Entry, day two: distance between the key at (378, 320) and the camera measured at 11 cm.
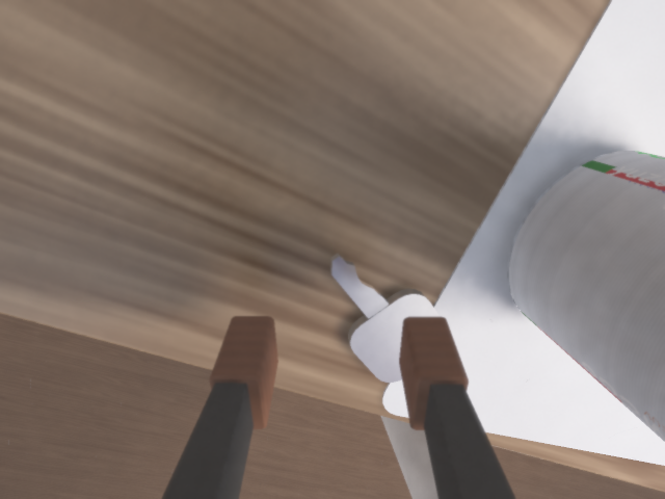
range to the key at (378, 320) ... 11 cm.
